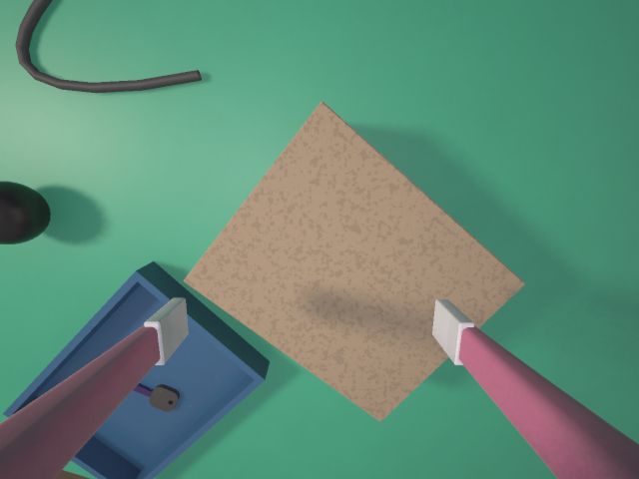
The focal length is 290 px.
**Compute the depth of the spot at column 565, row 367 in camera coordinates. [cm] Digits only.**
23.4

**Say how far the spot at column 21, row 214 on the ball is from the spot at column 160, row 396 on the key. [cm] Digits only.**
15.9

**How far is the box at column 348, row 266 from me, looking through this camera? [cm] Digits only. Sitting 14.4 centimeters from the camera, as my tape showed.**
14.4

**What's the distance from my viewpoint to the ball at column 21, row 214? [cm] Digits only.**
16.3

